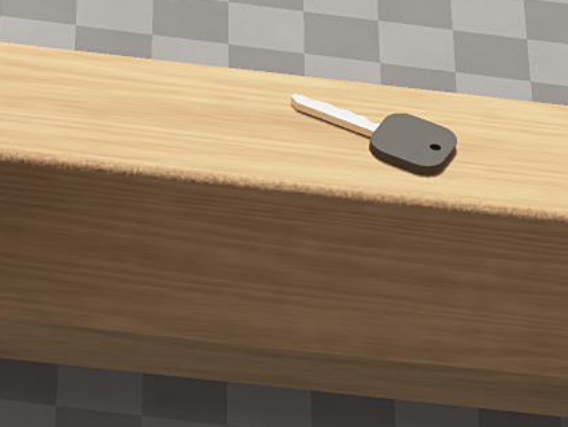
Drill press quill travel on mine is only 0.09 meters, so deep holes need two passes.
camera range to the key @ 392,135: 1.61 meters.
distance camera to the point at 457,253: 1.56 meters.
